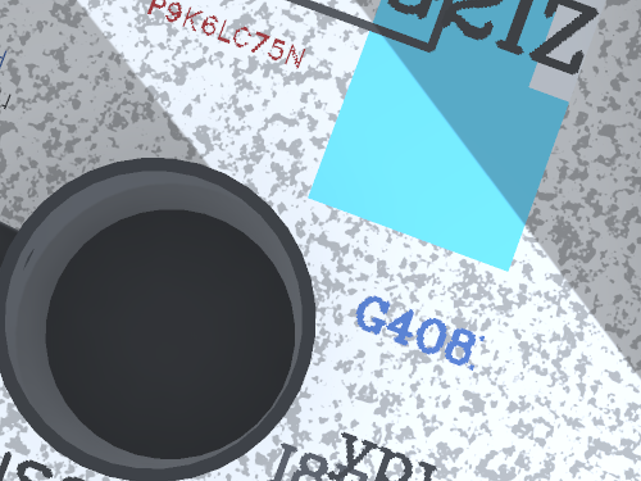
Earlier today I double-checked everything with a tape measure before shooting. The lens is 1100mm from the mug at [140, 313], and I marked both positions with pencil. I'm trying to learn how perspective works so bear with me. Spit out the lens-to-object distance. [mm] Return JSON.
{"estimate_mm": 1100}
